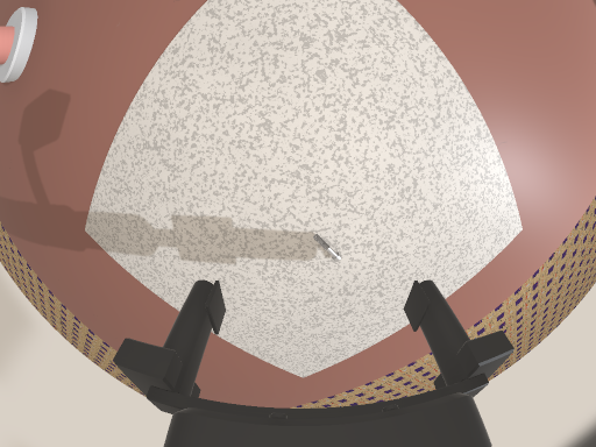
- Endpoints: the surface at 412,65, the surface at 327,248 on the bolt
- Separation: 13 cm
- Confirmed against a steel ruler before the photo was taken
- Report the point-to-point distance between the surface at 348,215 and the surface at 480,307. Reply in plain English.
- Straight line: 20.8 cm.
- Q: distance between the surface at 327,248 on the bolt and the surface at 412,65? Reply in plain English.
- It comes to 13 cm.
